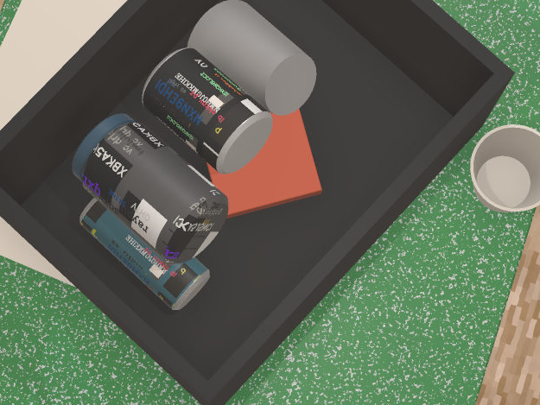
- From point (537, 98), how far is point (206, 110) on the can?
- 0.37 m
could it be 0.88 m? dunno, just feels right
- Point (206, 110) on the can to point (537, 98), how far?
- 0.37 m
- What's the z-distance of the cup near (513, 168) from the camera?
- 1.75 m
